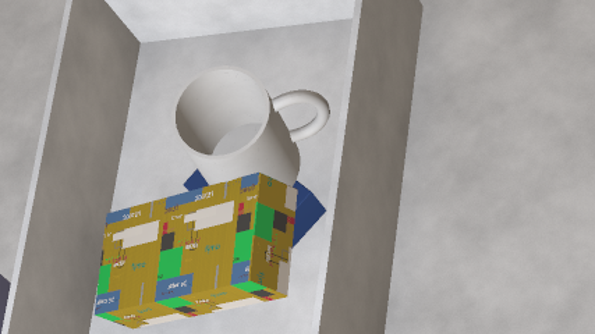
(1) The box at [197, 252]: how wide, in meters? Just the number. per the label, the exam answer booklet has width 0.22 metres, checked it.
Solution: 0.09
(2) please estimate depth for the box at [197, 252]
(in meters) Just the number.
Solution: 1.53
